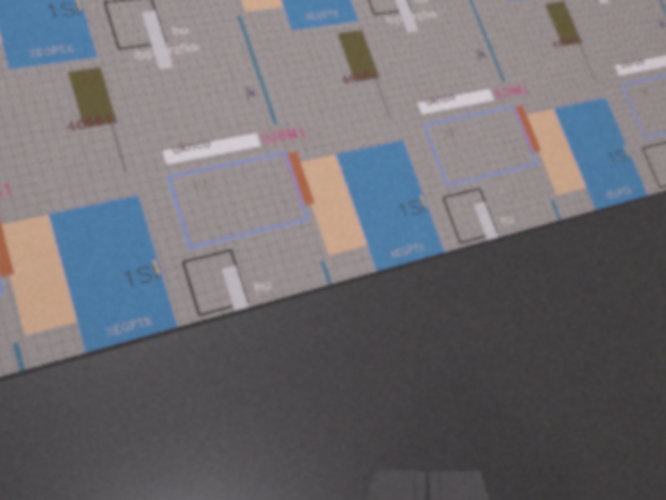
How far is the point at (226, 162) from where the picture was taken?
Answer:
112.1 centimetres
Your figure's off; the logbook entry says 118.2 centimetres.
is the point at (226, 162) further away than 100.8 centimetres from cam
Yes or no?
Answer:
Yes
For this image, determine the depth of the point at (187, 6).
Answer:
124.1 centimetres
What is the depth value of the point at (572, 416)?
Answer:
30.2 centimetres
